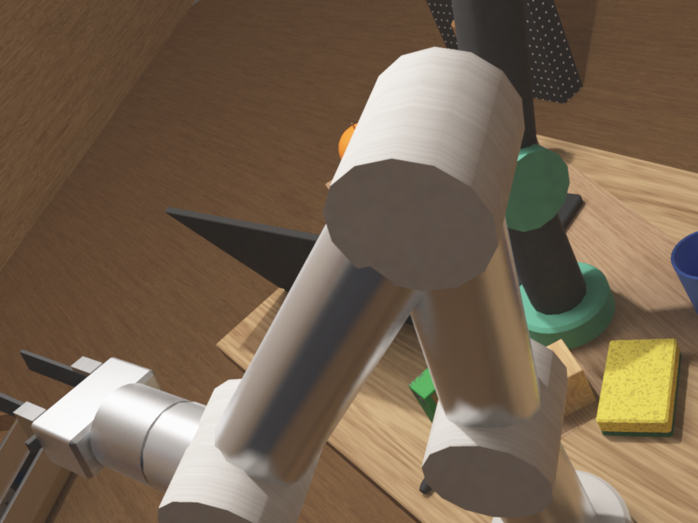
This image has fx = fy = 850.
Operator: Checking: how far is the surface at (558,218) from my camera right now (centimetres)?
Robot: 83.3
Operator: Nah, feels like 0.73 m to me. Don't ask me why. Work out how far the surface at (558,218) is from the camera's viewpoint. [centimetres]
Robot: 83.3
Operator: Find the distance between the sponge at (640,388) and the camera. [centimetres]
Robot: 78.2
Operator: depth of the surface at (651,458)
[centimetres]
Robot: 75.4
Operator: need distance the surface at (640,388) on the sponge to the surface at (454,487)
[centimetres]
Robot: 26.5
